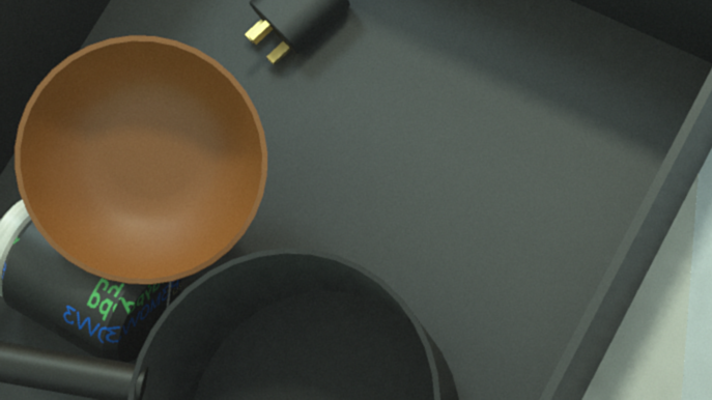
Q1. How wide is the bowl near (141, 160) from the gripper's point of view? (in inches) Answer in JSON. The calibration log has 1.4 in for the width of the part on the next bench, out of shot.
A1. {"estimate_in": 5.5}

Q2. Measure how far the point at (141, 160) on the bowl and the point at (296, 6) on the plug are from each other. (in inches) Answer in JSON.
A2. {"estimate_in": 5.5}

